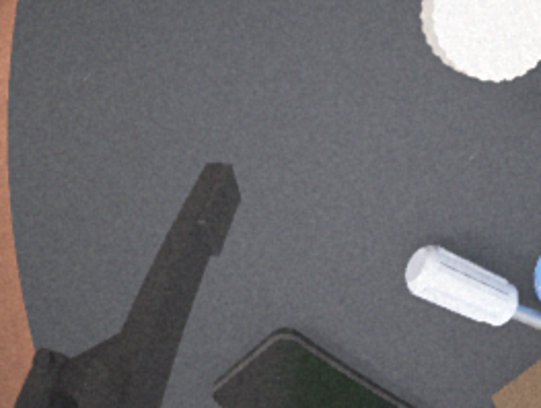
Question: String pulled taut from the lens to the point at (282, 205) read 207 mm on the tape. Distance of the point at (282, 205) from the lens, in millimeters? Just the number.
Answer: 207

